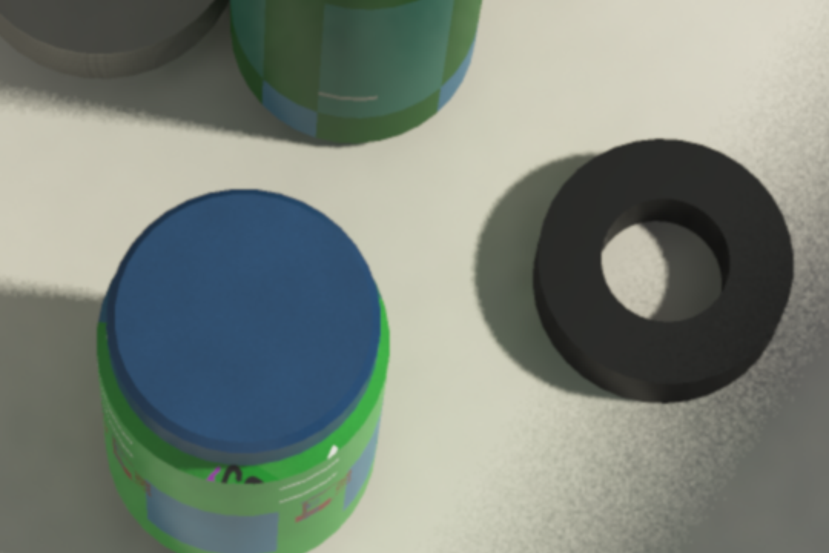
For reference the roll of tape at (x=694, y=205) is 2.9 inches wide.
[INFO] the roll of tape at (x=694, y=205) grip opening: 2.9 inches
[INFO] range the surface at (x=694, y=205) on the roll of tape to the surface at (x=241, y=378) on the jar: 7.6 inches
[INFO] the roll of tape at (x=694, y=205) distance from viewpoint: 49.4 inches
